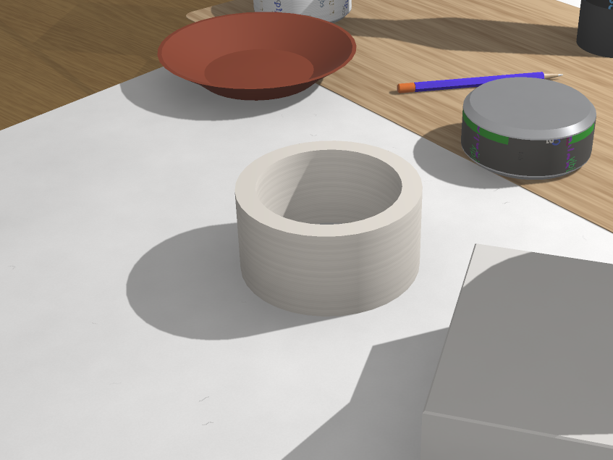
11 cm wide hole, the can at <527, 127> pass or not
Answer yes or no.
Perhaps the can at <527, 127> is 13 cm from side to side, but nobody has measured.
Yes
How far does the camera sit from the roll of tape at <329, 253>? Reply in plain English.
That's 47 cm.
